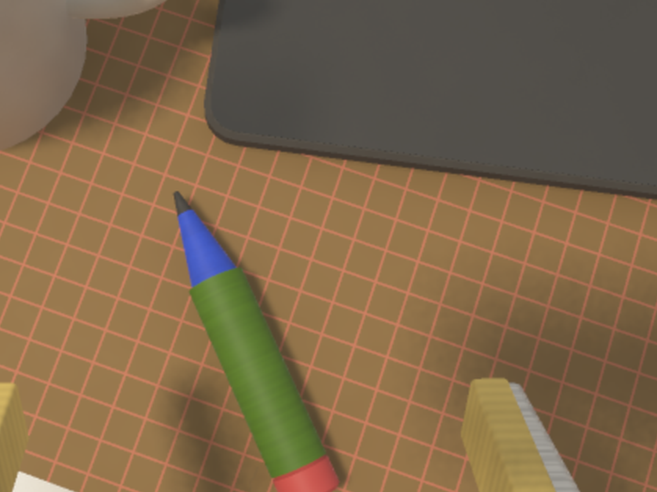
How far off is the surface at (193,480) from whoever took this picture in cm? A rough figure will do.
21 cm
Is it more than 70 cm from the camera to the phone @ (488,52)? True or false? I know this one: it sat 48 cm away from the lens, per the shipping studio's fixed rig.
false
